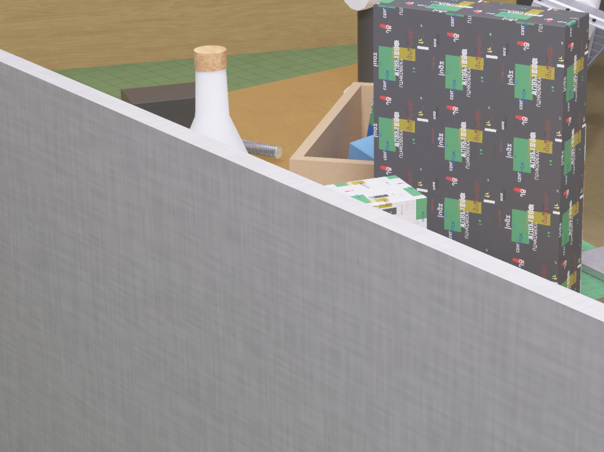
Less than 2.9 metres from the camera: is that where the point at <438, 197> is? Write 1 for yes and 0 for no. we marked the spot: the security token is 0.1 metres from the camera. 1
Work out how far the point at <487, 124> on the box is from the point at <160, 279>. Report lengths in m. Around 0.45 metres
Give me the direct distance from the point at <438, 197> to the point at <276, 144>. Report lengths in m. Around 0.62 metres
